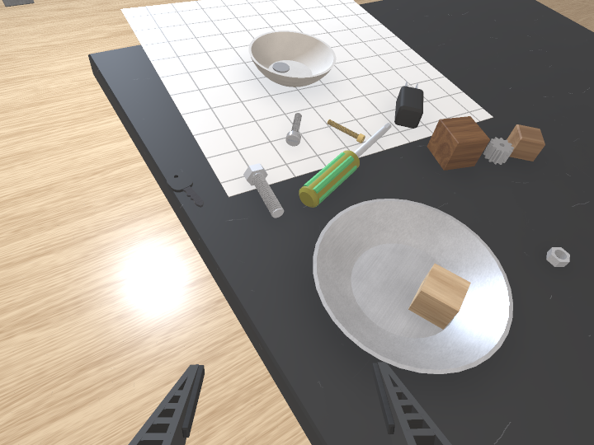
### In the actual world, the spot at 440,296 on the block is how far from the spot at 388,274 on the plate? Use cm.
5.2 centimetres

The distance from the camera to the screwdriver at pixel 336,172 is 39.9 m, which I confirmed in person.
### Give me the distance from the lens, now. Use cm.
About 39.9 centimetres, going by the photo. Is 39.9 m a typo?

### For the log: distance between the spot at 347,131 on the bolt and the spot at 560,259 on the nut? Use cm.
23.7 centimetres

